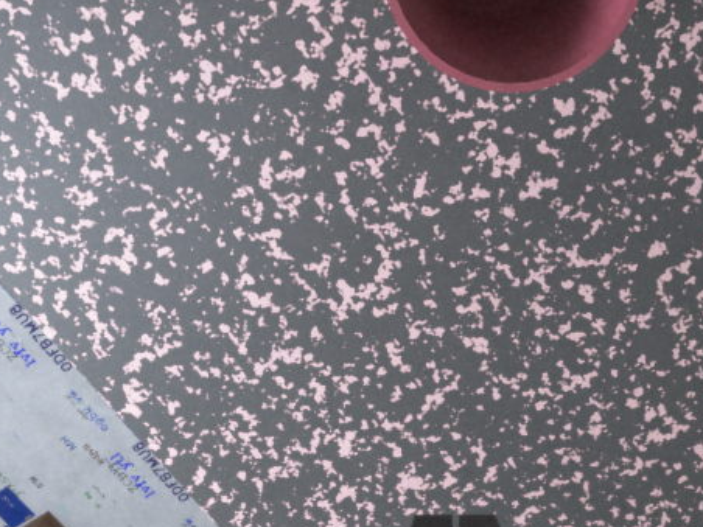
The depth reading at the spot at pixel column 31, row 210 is 16.9 in.
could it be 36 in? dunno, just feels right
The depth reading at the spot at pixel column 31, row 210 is 16.9 in.
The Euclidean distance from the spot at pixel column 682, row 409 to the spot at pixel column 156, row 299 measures 10.3 in.
